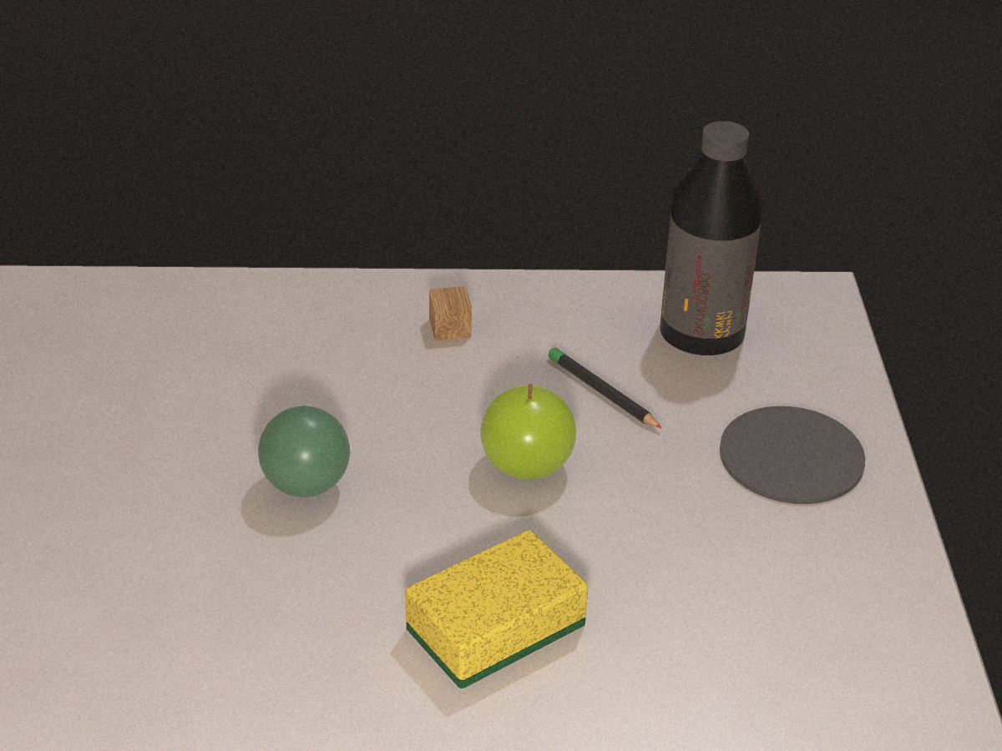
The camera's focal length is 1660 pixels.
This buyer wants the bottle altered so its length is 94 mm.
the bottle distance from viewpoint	1109 mm
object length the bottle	166 mm
